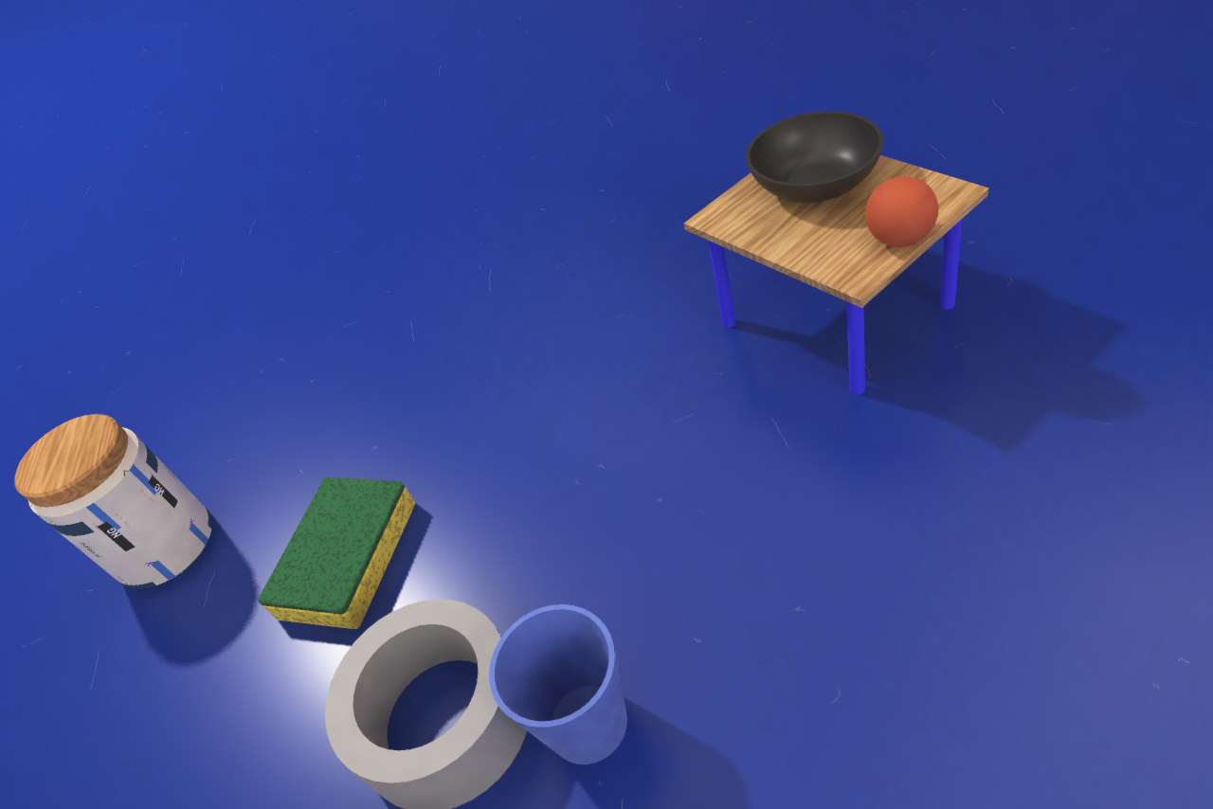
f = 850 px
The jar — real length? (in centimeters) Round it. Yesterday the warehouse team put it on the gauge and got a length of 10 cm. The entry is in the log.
10
